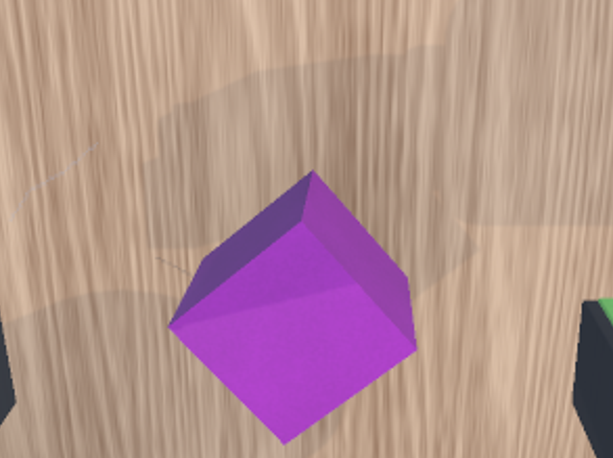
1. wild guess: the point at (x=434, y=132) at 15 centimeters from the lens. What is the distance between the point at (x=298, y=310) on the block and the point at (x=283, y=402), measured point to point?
Estimated: 1.8 centimeters.
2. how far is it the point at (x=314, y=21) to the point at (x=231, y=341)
Roughly 5.9 centimeters.
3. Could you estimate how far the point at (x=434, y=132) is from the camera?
Roughly 14.5 centimeters from the viewpoint.
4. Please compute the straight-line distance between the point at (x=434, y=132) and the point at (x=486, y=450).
Looks like 7.3 centimeters.
